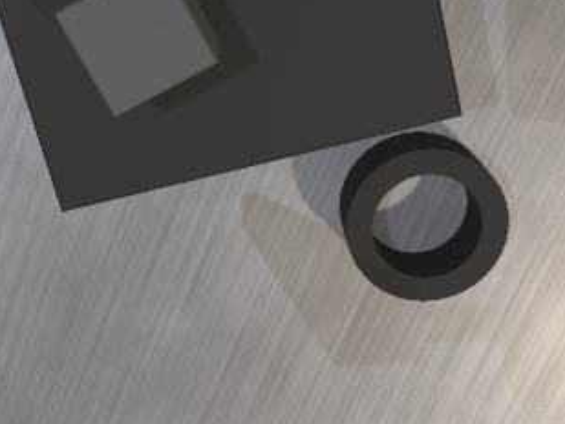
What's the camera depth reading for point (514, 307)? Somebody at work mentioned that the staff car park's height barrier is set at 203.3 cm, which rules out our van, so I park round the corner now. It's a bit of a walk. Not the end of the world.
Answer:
30.1 cm.
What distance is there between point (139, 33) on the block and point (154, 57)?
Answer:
0.5 cm.
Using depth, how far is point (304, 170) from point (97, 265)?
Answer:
7.2 cm.
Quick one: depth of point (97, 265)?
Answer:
28.9 cm.
